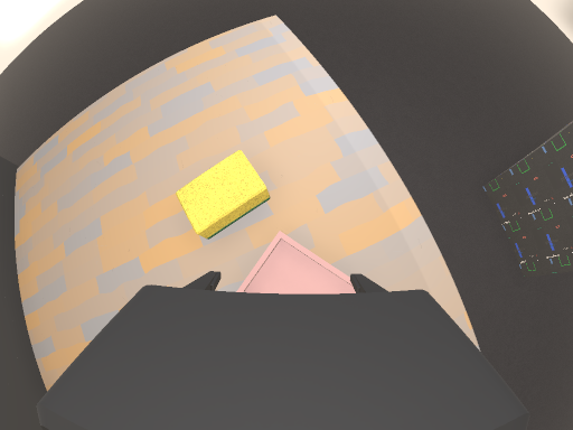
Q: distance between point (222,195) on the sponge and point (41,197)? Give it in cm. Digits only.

41.5

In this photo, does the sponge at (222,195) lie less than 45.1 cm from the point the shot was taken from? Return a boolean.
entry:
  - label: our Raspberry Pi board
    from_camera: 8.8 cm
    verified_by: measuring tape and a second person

true

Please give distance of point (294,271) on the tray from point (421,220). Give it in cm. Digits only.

17.2

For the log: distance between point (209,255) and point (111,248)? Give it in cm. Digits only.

16.1

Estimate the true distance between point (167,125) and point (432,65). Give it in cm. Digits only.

155.8

